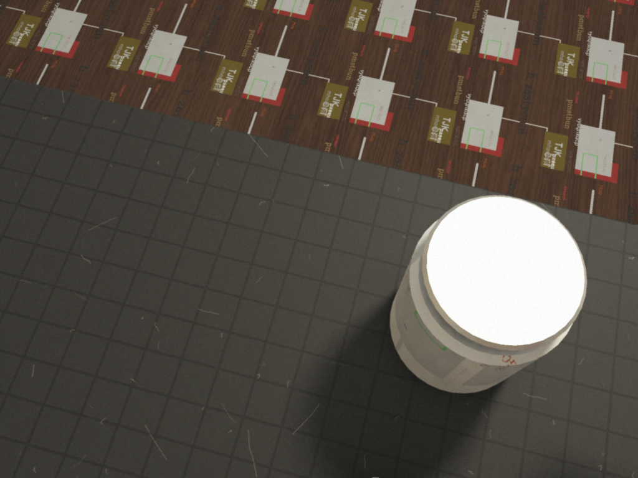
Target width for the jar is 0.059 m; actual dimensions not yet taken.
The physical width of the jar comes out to 0.079 m.
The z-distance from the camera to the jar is 0.29 m.
